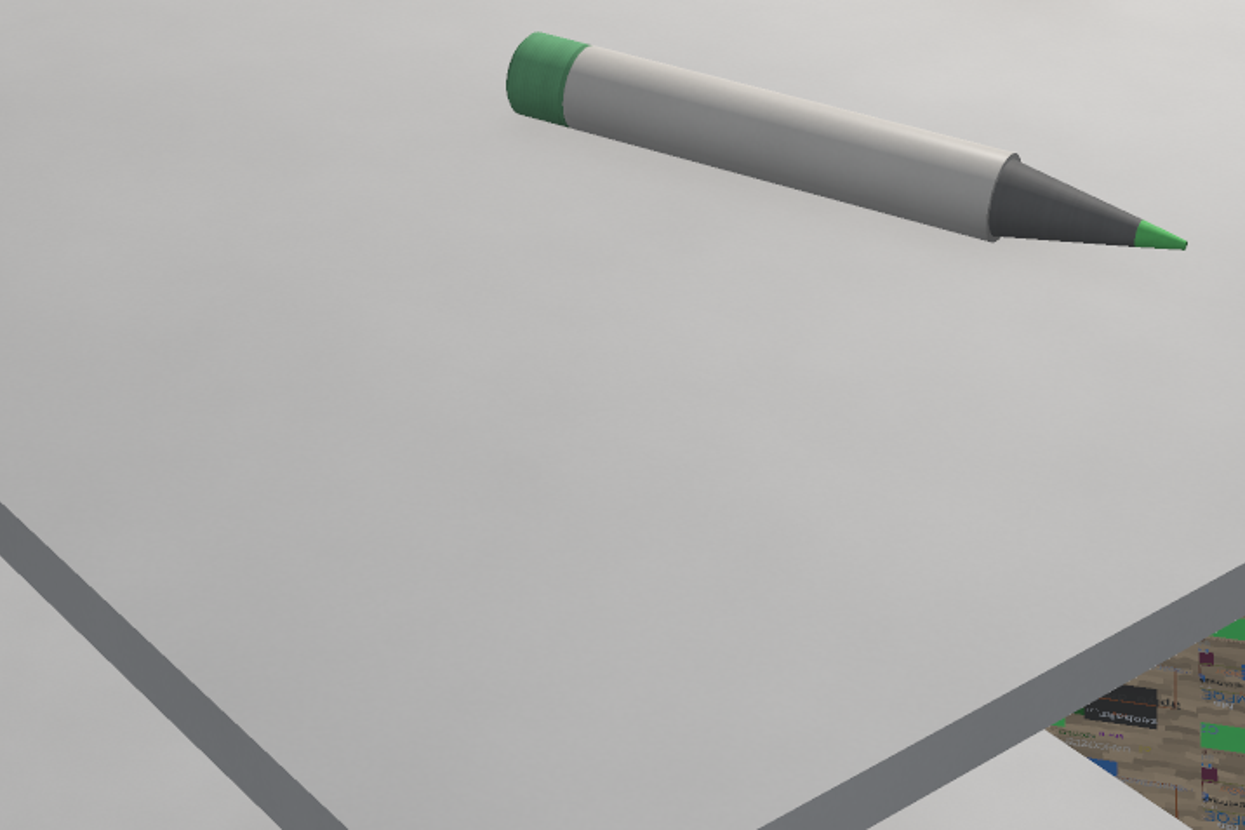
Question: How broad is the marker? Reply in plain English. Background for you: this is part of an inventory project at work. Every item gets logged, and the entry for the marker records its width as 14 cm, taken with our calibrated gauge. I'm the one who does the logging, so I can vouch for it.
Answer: 14 cm can't be right. It looks like about 14 mm.

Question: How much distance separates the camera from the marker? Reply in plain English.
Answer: Its depth is about 411 mm.

